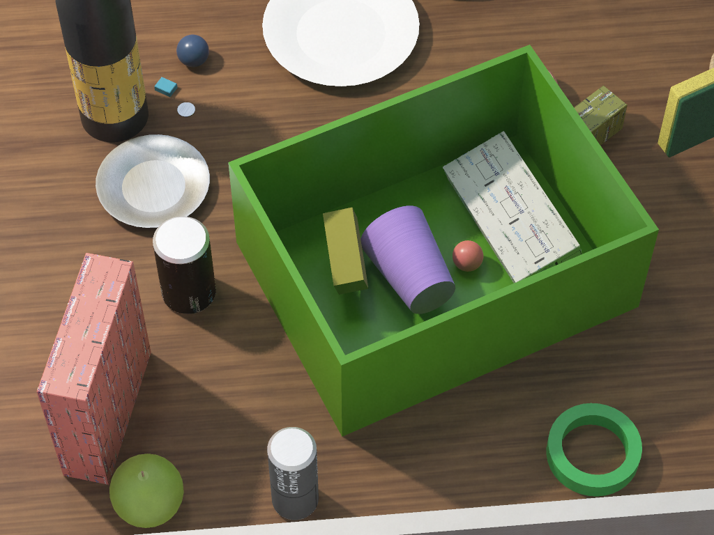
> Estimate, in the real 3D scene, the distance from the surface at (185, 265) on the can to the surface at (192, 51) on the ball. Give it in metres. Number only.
0.39
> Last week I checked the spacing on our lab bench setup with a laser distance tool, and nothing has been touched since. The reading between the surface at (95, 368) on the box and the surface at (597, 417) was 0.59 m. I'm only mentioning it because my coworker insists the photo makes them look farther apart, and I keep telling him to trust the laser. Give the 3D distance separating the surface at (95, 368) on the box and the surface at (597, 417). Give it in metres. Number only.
0.59
